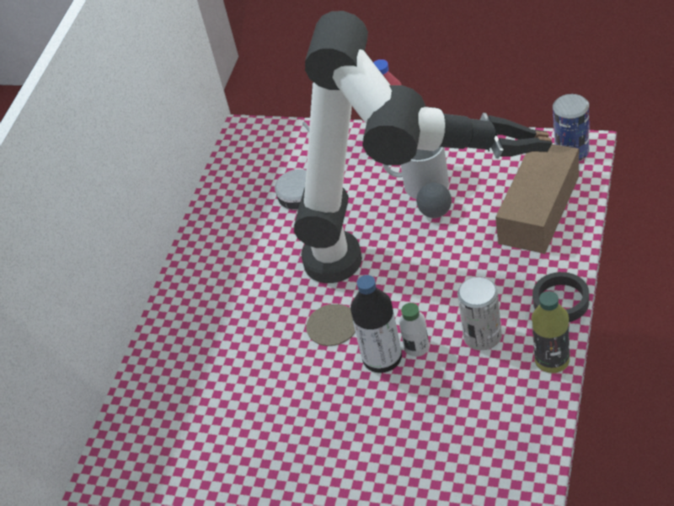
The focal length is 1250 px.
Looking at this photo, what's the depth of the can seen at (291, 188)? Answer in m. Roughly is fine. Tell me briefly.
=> The can seen at (291, 188) sits about 2.4 m away.
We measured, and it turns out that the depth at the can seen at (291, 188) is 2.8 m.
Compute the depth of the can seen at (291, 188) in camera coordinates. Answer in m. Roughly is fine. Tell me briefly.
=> I'll go with the given 2.8 m.
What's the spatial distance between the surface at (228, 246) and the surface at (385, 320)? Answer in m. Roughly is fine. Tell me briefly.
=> It comes to 0.5 m.
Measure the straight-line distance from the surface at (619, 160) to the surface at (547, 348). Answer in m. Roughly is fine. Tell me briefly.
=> Straight line: 1.9 m.
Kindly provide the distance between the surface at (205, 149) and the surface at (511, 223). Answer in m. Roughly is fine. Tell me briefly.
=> 0.8 m
